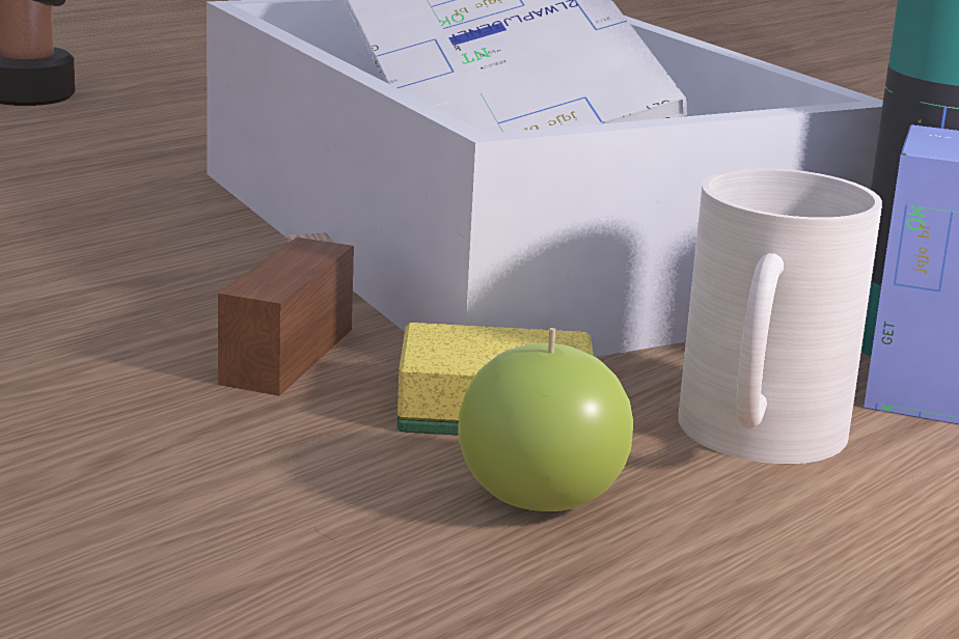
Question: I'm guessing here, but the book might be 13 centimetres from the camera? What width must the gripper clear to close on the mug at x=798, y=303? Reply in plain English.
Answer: Close to 7.6 centimetres.

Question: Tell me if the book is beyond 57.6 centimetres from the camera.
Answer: Yes.

